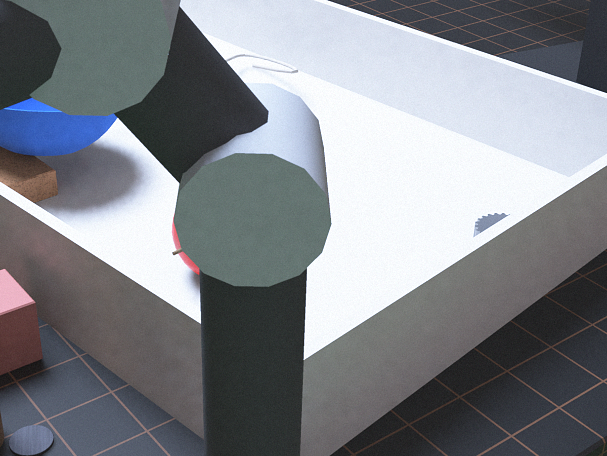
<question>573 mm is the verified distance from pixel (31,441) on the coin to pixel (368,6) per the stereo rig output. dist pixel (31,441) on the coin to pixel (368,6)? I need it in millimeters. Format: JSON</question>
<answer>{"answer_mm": 573}</answer>
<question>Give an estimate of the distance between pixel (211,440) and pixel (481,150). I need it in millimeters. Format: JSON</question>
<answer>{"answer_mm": 367}</answer>
